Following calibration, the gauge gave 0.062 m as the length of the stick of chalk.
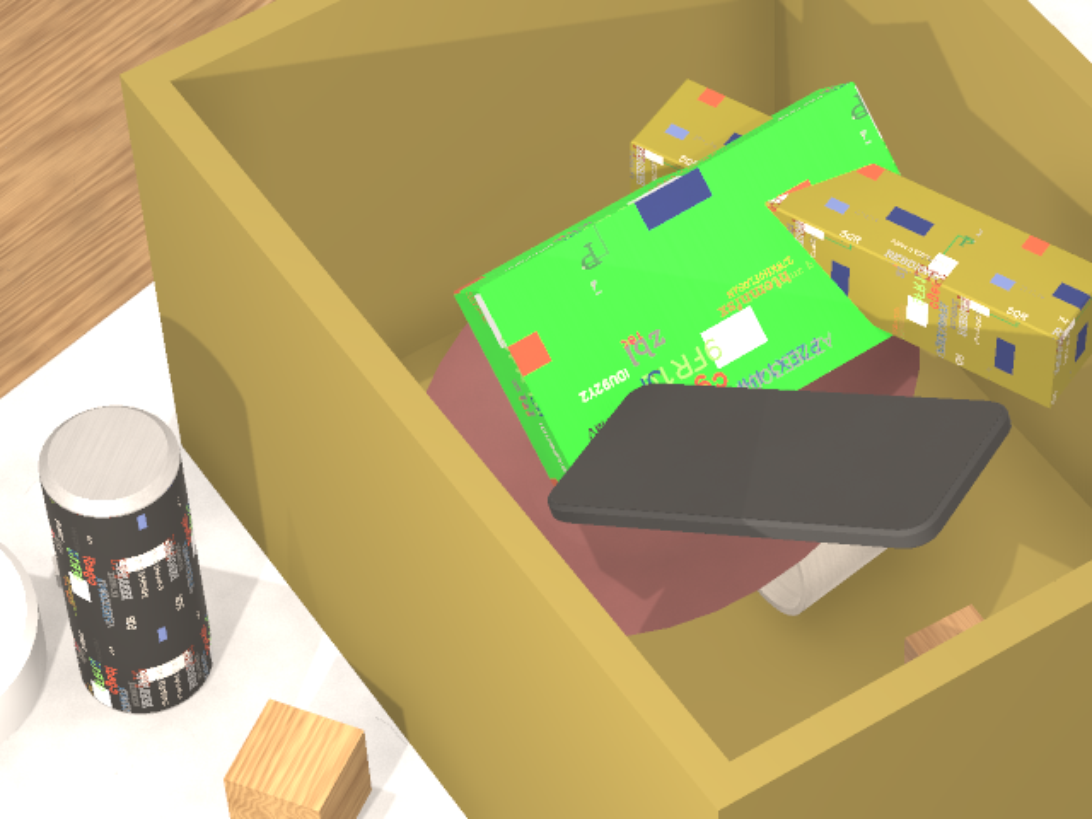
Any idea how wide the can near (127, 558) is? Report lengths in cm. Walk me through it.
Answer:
Depth ≈ 167.4 cm
Edges: (60, 571), (195, 548)
Size in the image = √((195 - 60)² + (571 - 548)²) = 137 px
Focal length ≈ 4420 px
True size = depth · size in the image / focal length = 167.4 · 137 / 4420 = 5.2 cm
